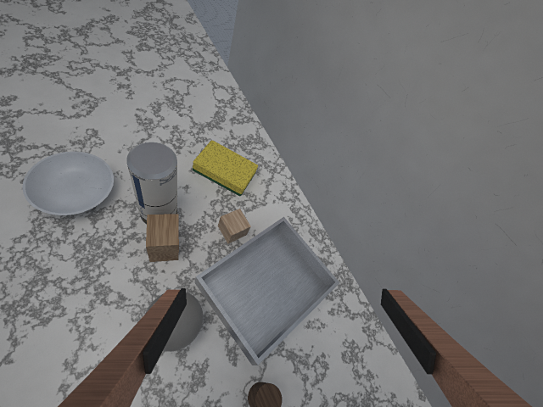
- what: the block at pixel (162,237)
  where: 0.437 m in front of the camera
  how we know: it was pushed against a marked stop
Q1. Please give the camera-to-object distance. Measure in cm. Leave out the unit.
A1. 43.7

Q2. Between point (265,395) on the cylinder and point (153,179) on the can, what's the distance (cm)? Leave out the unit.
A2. 34.4

